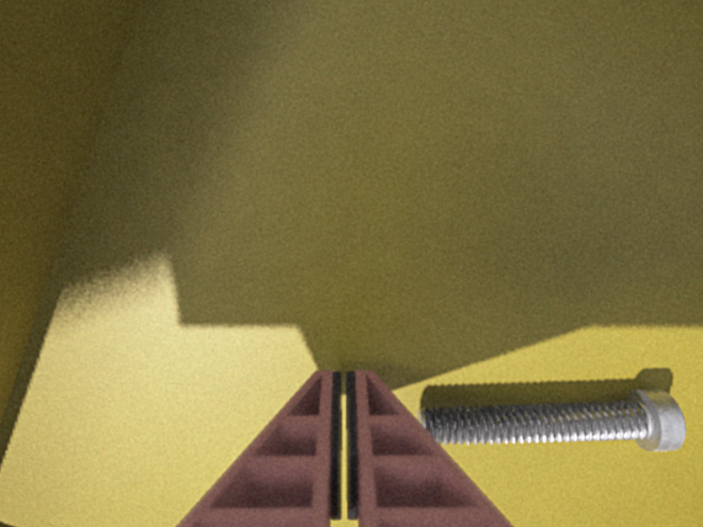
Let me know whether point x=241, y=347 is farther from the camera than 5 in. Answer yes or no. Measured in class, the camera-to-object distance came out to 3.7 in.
no
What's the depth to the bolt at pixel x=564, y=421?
roughly 3.6 in
